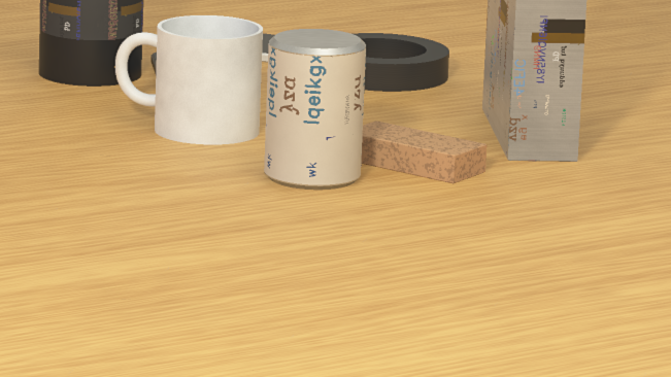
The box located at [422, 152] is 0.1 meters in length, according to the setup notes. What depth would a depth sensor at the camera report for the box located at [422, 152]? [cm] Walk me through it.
Physical span = 10.0 cm, as given
Endpoints: (362, 141), (485, 167)
Span in pixels = sqrt((485 - 362)^2 + (167 - 141)^2) = 126 px
Focal length ≈ 3390 px
Distance = focal length * physical span / span in pixels = 3390 * 10.0 / 126 = 269.0 cm
